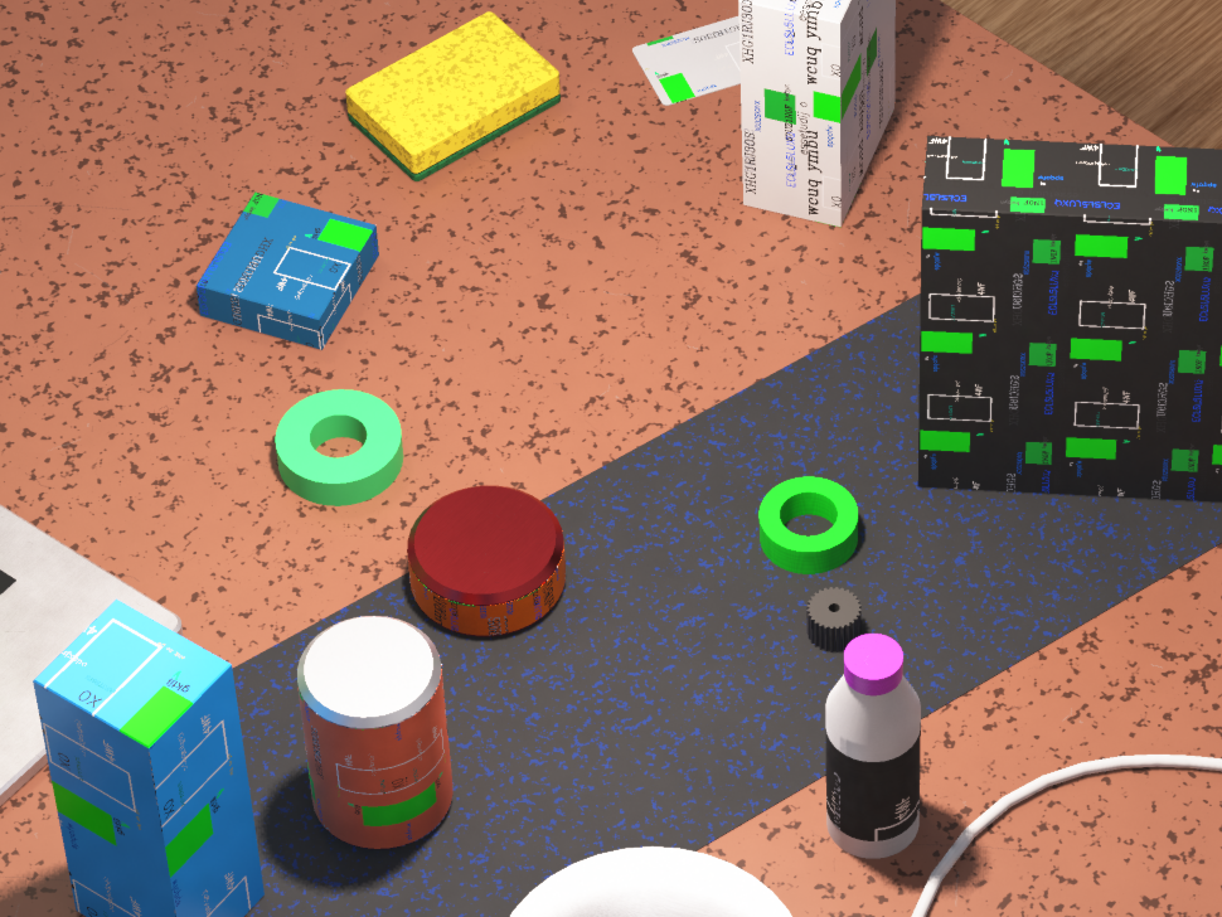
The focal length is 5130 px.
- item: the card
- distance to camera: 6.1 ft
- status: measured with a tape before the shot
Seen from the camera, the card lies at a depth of 6.1 ft.
